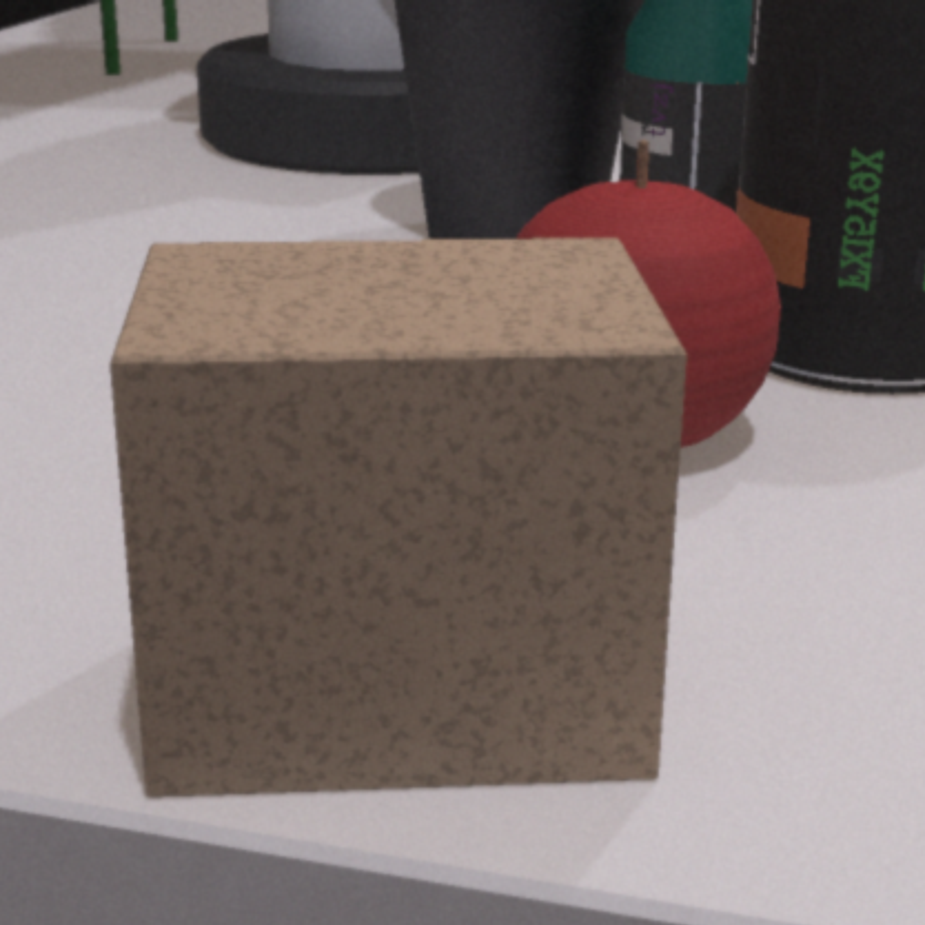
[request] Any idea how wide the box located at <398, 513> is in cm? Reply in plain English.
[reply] Width-wise, the box located at <398, 513> comes in at 8.1 cm.
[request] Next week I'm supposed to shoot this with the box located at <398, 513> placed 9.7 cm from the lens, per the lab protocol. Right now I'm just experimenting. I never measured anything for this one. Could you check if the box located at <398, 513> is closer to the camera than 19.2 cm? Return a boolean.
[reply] False
